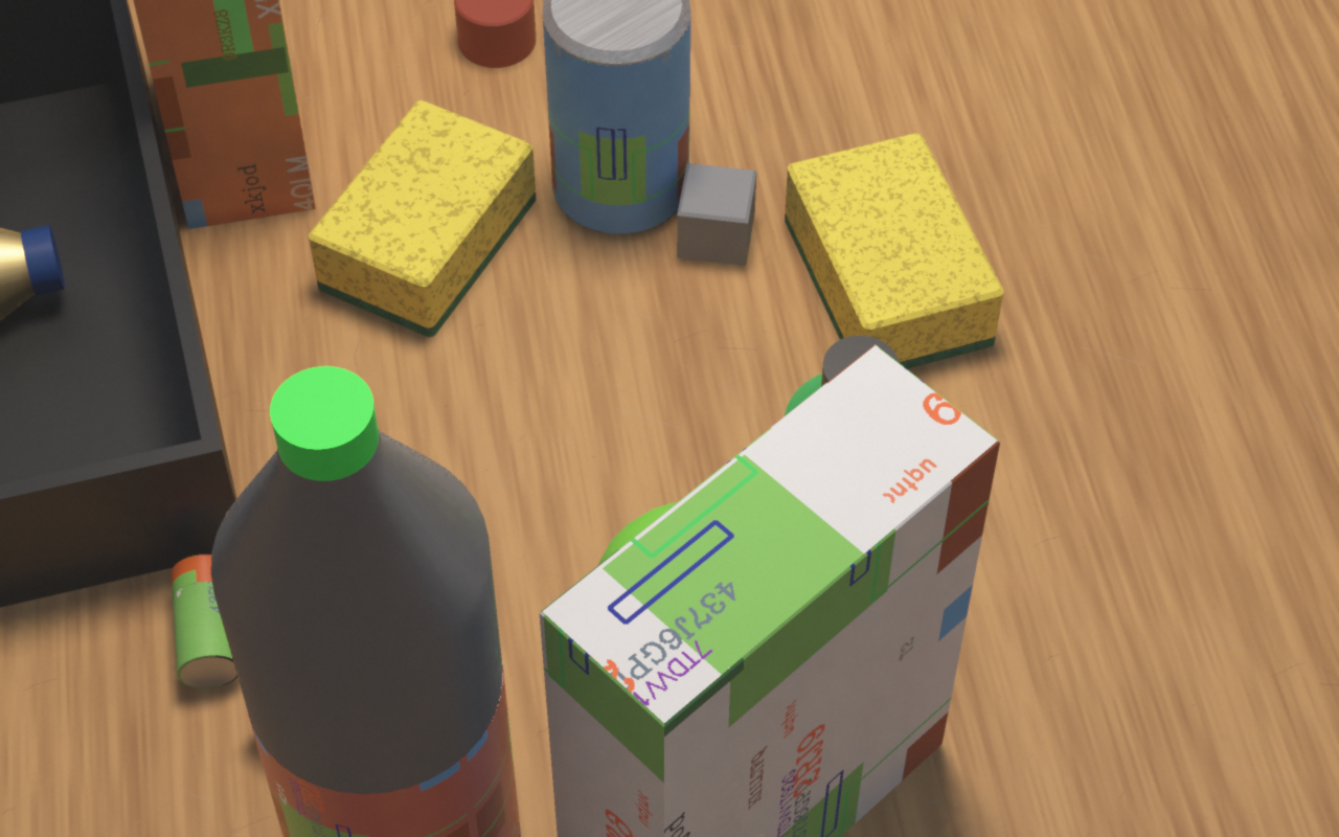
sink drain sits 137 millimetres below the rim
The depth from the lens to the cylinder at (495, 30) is 1187 millimetres.
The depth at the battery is 984 millimetres.
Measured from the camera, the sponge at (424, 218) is 1098 millimetres away.
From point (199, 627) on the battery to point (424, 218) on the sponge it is 225 millimetres.
